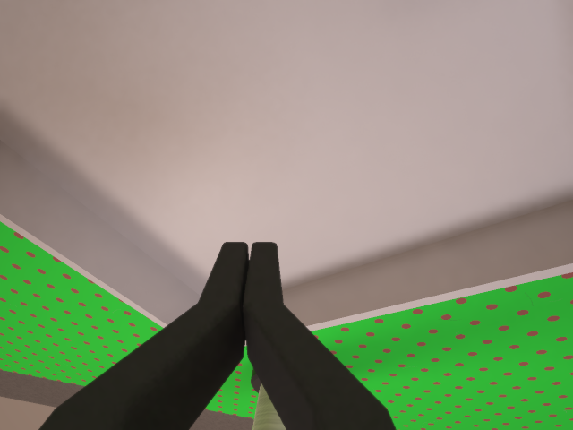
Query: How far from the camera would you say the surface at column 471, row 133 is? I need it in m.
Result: 0.147 meters, roughly.
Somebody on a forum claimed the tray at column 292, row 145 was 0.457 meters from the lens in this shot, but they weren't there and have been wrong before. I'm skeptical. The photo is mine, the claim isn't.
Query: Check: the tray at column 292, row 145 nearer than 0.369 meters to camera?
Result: yes
